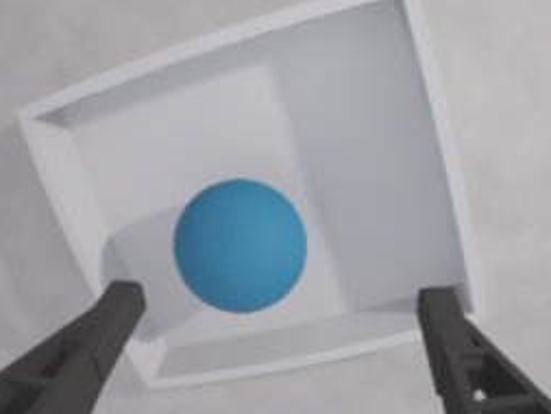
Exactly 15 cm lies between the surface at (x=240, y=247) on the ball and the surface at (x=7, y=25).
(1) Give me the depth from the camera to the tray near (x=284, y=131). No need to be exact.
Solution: The camera is 19 cm from the tray near (x=284, y=131).
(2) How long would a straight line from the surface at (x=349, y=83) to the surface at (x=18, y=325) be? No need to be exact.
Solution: 23 cm
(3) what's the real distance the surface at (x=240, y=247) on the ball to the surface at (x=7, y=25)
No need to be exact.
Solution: I get 15 cm.
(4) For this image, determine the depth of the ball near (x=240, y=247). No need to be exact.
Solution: Depth: 16 cm.
